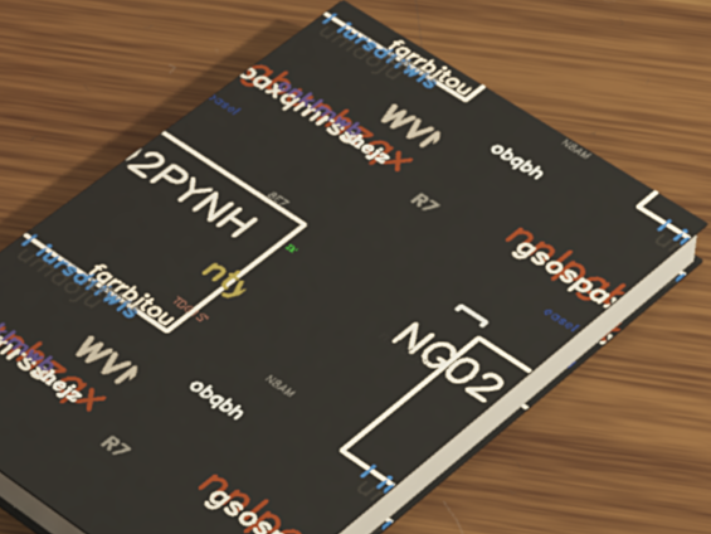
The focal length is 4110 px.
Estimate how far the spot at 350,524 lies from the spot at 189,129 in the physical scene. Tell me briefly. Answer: Roughly 5.3 in.
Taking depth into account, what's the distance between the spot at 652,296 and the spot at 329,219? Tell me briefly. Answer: approx 3.2 in
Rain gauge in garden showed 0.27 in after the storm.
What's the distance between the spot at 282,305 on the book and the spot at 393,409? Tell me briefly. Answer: Around 1.7 in.
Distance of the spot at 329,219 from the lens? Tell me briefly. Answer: Its depth is about 39.6 in.
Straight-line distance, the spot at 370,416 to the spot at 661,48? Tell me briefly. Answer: 6.4 in or so.
